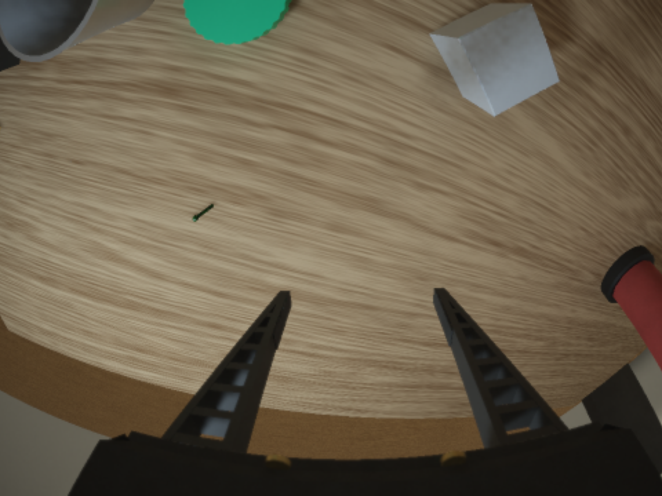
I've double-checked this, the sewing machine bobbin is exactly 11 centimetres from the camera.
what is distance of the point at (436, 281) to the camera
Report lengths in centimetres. 30.1 centimetres, roughly.
